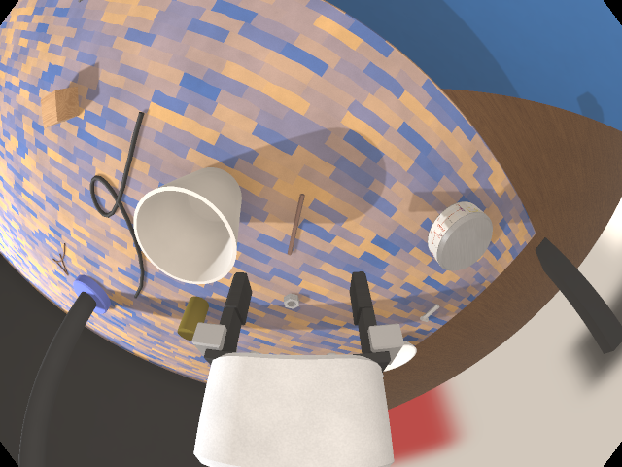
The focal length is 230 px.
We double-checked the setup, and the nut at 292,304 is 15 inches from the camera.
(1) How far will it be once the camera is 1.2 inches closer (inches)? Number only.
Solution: 13.8
